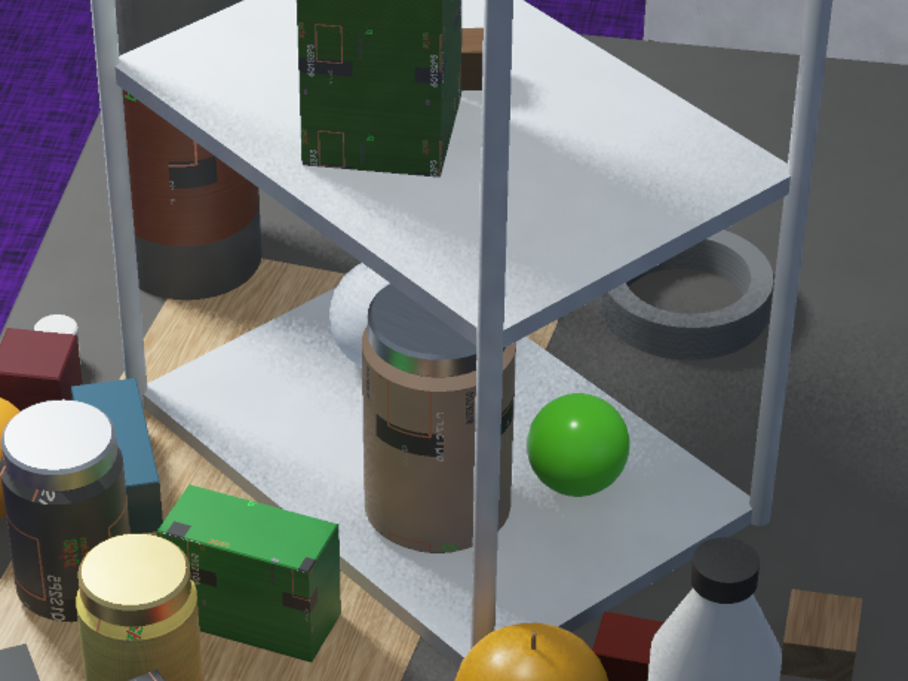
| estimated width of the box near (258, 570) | 9 centimeters |
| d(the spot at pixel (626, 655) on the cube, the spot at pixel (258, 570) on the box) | 19 centimeters |
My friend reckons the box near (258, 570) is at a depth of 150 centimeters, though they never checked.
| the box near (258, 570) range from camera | 148 centimeters |
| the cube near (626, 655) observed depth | 147 centimeters |
